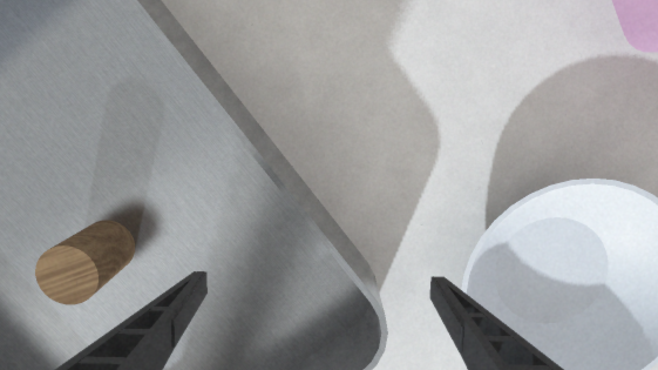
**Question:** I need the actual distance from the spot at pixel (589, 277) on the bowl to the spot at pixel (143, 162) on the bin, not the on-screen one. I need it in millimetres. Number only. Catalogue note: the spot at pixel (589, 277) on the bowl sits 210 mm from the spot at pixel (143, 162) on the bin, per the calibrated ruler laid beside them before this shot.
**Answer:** 210

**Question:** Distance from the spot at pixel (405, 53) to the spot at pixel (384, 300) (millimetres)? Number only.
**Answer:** 114

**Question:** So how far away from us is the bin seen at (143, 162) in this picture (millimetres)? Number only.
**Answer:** 195

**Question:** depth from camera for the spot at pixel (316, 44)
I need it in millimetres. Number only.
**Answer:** 187

